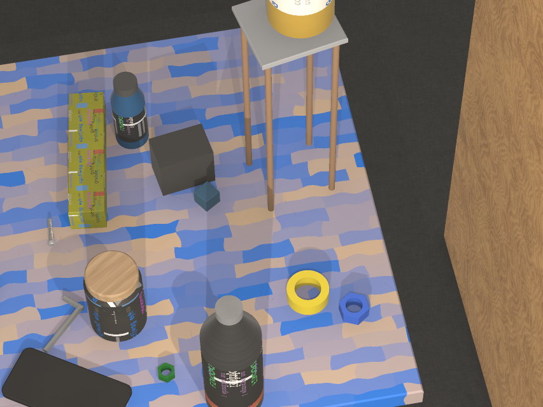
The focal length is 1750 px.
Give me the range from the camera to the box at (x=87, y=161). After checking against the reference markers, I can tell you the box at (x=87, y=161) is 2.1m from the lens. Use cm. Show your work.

Distance from the camera = 210.0 cm (as stated)
No estimate is needed, so the answer is 210.0 cm.
